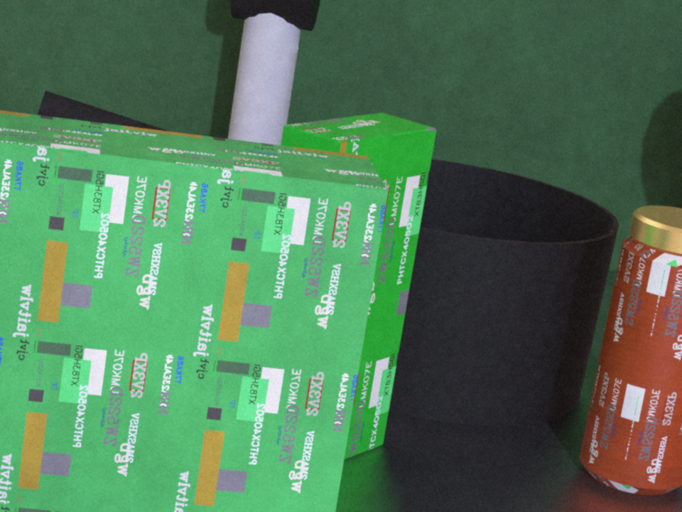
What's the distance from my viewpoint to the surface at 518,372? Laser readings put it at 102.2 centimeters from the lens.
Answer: 102.2 centimeters
